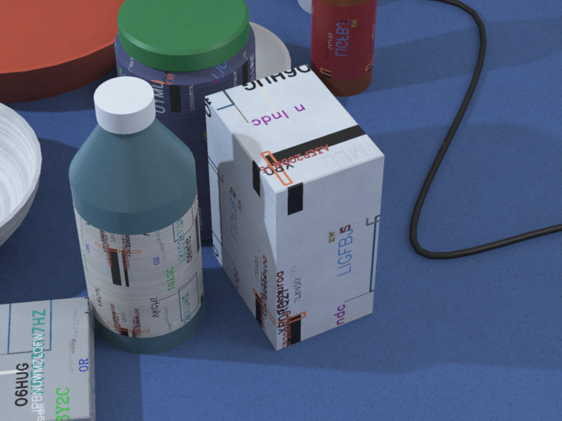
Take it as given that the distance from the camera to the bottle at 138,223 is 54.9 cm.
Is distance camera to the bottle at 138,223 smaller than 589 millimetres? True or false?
True

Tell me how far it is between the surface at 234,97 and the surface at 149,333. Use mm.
Approximately 122 millimetres

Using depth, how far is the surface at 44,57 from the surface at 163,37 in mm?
Approximately 215 millimetres

